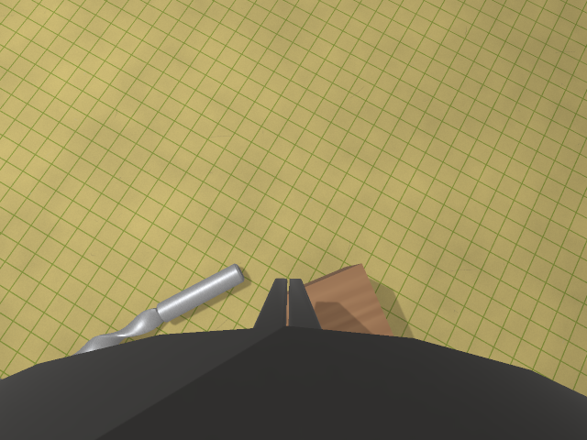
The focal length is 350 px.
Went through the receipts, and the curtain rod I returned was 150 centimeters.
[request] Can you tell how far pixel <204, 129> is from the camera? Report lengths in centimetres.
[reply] Approximately 24.1 centimeters.
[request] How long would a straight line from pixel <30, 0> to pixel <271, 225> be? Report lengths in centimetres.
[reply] Approximately 24.6 centimeters.
